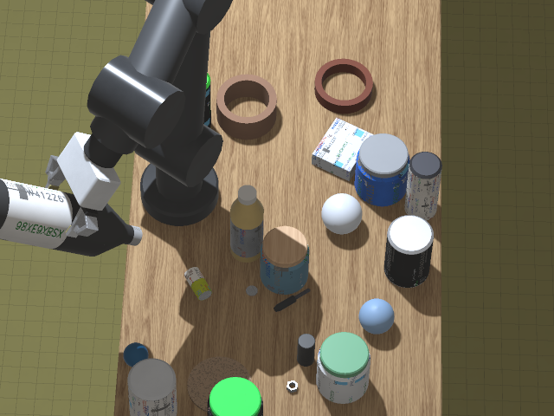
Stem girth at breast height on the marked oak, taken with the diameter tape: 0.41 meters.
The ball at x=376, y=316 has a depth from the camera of 4 meters.
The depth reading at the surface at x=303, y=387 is 4 meters.
